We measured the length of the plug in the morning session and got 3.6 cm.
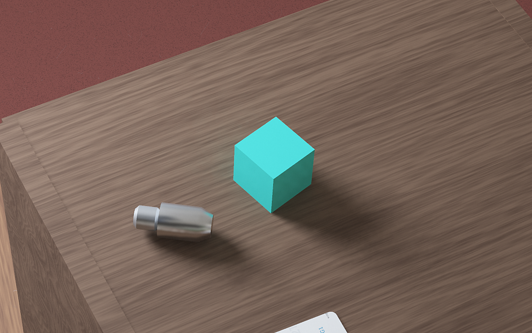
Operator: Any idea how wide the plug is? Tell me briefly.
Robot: 1.6 cm
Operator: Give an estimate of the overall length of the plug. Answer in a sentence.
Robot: It's 3.6 cm long.
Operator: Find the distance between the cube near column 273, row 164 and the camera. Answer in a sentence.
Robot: It's 70 cm away.
